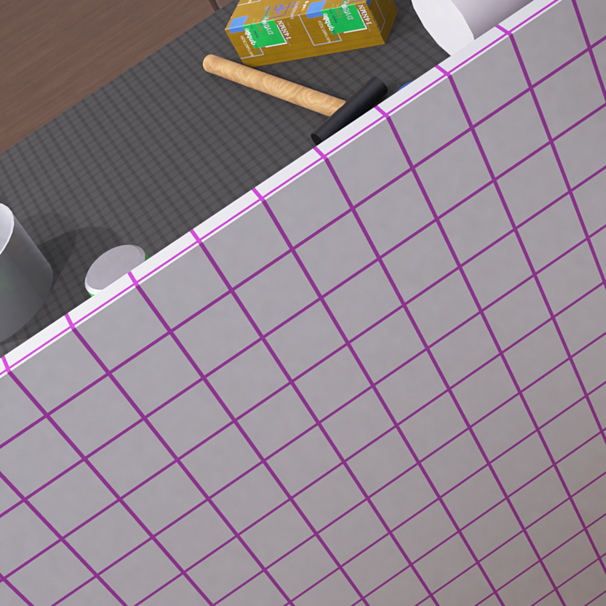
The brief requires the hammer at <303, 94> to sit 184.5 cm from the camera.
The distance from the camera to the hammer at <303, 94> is 163.7 cm.
